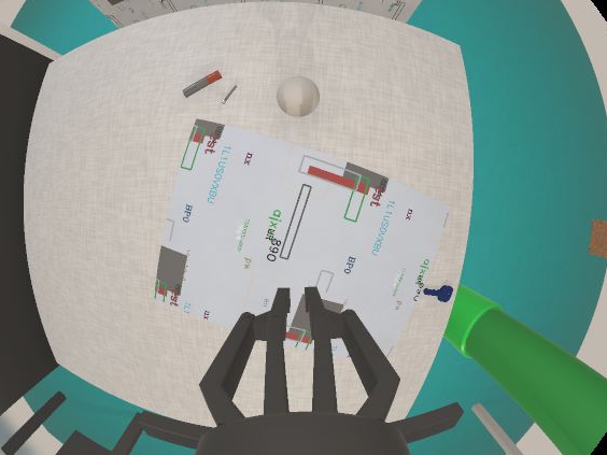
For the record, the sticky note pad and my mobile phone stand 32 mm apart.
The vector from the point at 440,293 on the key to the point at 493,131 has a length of 1156 mm.
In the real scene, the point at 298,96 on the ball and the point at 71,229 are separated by 341 mm, point to point.
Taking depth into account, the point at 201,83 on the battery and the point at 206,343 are 293 mm apart.
